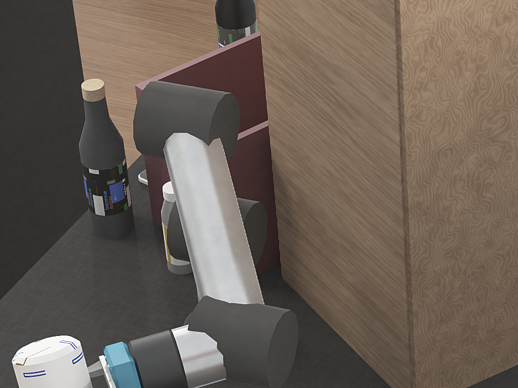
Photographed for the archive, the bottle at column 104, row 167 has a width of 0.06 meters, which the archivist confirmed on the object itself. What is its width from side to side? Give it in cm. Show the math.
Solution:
Real span ~ 6.0 cm (from the question)
So the width is 6.0 cm.
